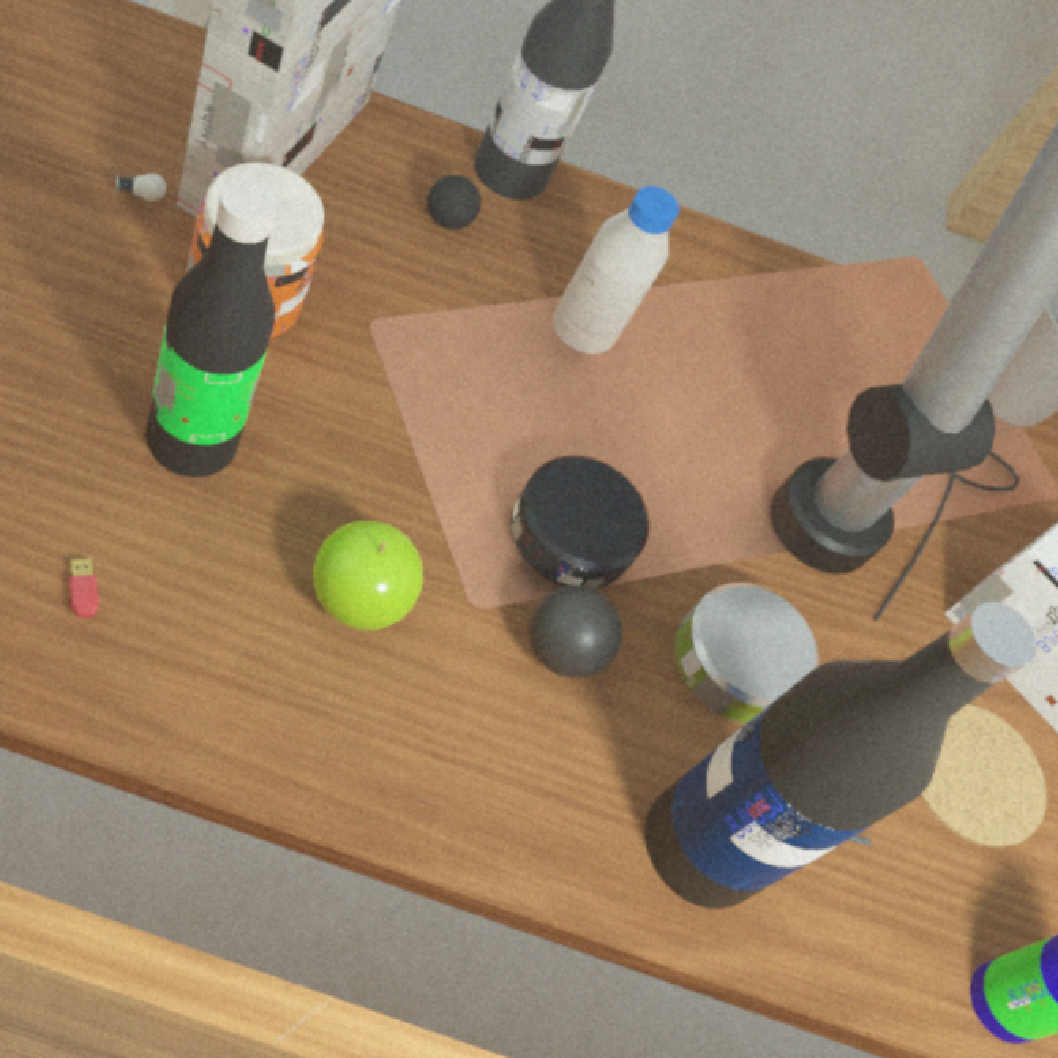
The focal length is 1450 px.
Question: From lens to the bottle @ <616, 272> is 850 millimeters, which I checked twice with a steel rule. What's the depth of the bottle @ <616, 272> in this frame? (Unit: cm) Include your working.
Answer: Depth = 85.0 cm, as given
Answer: 85.0 cm
